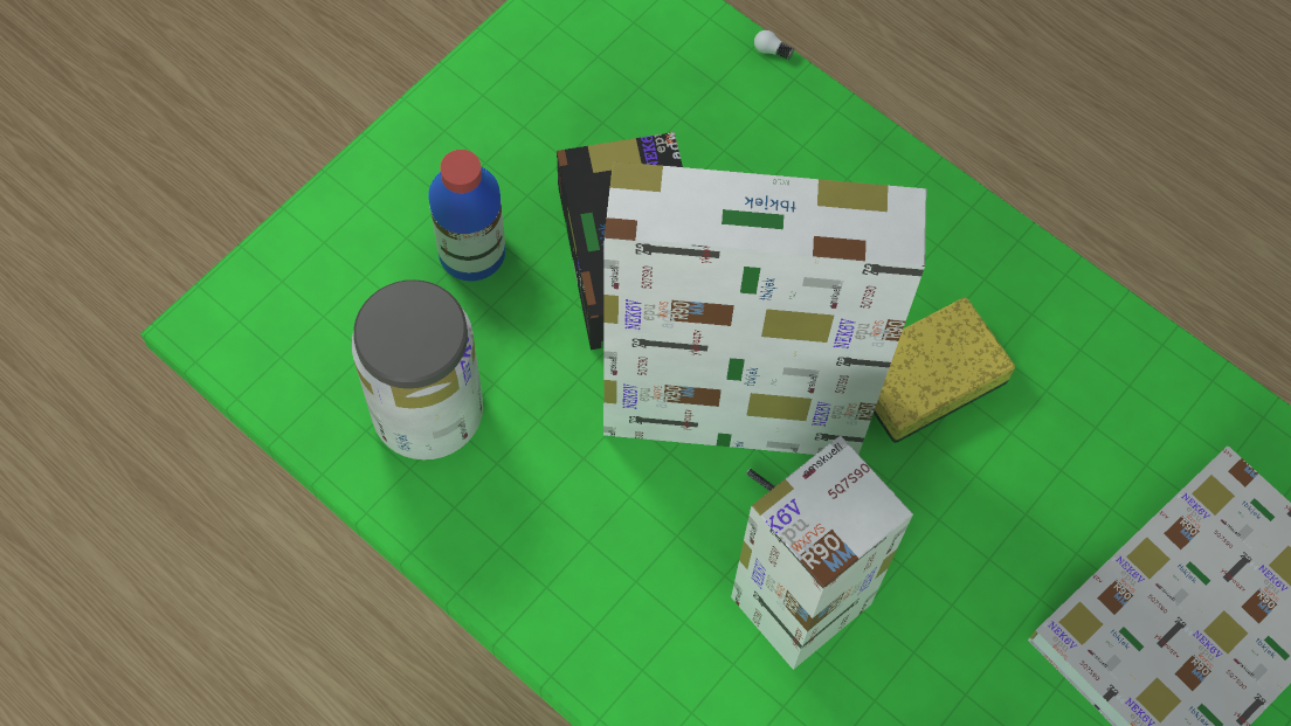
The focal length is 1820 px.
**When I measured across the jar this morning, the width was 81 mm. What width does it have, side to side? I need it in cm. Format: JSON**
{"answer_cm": 8.1}

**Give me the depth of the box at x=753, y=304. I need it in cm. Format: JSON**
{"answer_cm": 116.4}

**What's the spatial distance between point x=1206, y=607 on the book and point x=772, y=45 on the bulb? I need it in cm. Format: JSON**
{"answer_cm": 56.9}

